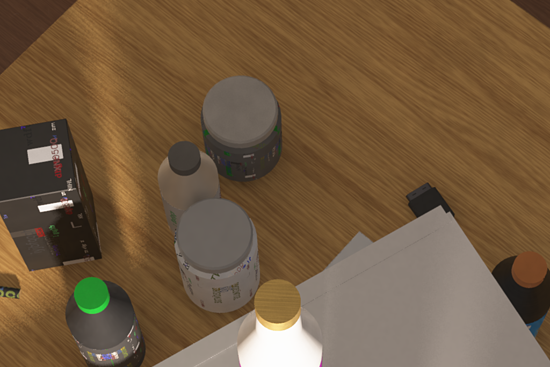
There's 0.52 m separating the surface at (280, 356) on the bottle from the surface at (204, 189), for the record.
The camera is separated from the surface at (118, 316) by 1.65 m.
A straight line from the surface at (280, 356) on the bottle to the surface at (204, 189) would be 0.52 m long.
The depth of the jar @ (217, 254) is 1.69 m.
